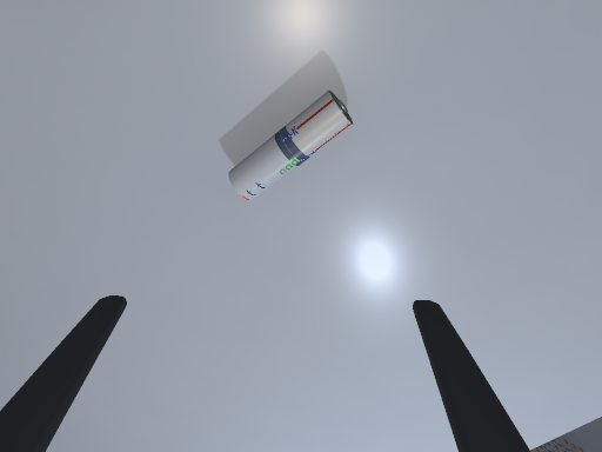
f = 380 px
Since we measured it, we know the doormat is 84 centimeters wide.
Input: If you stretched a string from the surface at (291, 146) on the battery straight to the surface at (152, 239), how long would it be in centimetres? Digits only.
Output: 12
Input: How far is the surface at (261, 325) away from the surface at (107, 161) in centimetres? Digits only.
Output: 15.8
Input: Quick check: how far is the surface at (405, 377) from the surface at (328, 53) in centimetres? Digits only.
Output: 26.7
